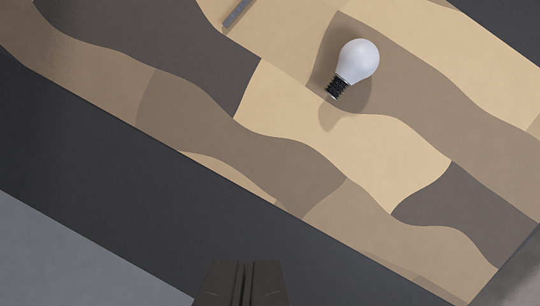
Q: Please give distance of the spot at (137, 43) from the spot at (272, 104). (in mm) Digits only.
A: 124
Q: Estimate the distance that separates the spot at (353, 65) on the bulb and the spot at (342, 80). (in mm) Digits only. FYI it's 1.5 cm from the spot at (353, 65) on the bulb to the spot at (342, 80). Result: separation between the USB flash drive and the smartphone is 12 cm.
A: 15
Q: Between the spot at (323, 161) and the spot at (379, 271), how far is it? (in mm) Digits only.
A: 127
